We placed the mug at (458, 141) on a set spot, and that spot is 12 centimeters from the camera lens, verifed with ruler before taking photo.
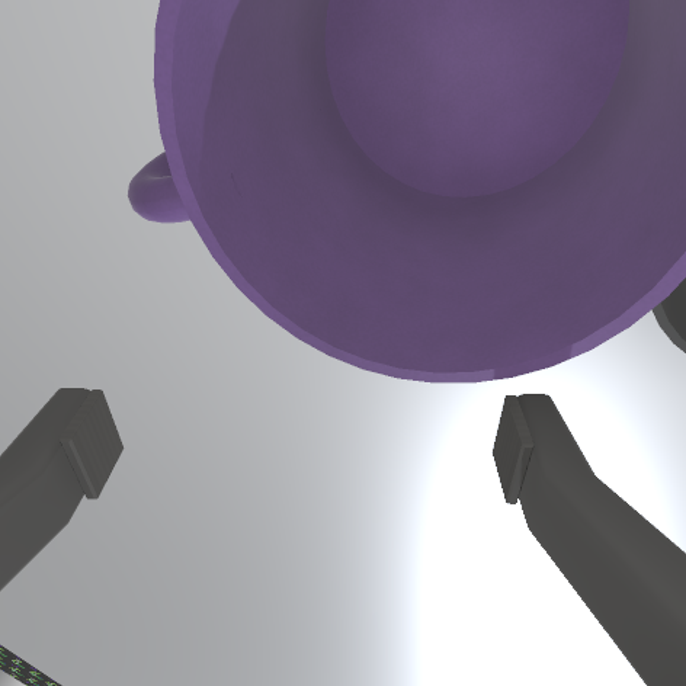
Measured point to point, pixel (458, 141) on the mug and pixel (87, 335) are 15 centimeters apart.
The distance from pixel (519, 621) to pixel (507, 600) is 2 centimeters.
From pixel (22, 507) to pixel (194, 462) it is 18 centimeters.
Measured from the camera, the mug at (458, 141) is 12 centimeters away.
